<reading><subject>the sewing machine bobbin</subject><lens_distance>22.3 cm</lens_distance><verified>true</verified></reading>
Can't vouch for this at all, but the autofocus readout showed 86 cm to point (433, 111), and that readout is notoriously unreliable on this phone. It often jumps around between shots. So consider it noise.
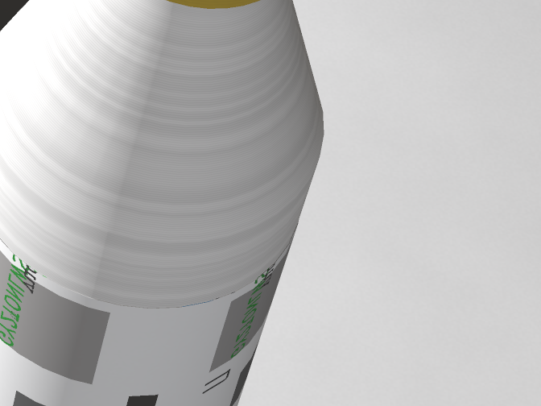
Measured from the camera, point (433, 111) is 57.2 cm away.
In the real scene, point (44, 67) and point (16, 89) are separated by 0.8 cm, point to point.
